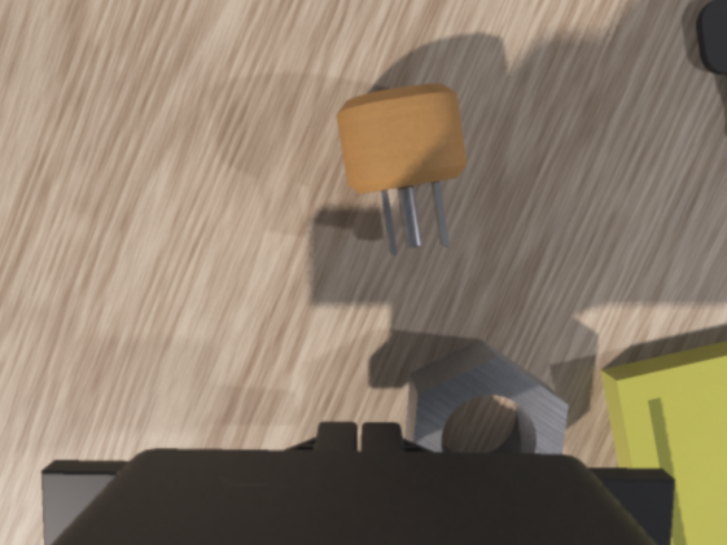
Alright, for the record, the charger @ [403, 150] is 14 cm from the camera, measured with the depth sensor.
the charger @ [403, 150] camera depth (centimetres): 14
